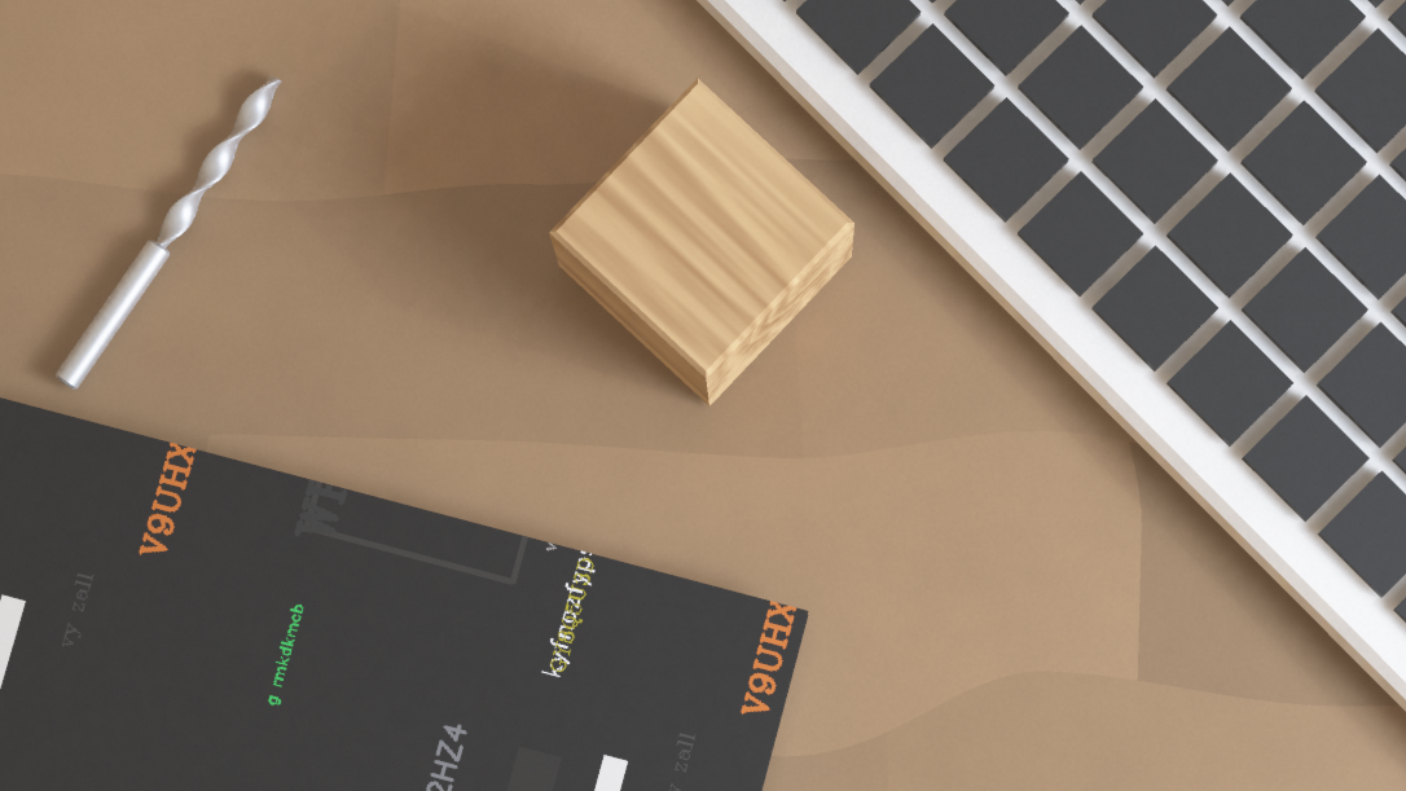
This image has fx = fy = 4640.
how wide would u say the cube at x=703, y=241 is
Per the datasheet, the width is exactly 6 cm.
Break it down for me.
Physical size ~ 6.0 cm (as stated)
So the width is 6.0 cm.
